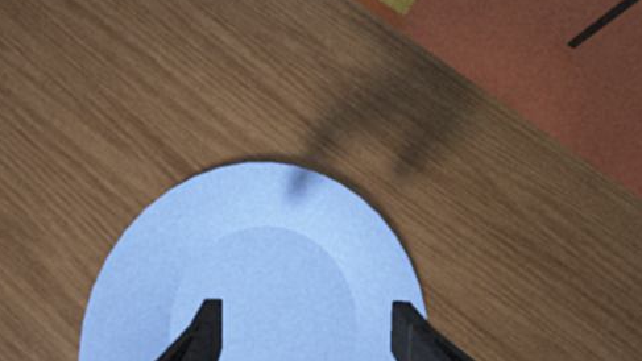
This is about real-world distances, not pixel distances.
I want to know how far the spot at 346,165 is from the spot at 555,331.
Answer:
About 214 millimeters, straight-line.
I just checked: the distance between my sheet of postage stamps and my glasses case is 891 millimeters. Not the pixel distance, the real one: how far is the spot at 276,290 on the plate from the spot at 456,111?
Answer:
Somewhere around 255 millimeters.
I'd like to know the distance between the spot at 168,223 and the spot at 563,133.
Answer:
My estimate is 1948 millimeters.
